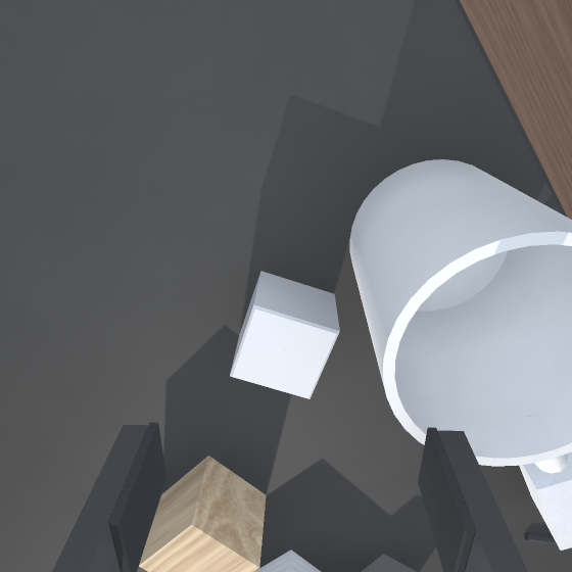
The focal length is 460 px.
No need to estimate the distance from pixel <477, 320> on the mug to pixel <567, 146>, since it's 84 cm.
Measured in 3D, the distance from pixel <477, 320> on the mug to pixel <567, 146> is 84 cm.
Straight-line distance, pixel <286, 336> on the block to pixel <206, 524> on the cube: 11 cm.
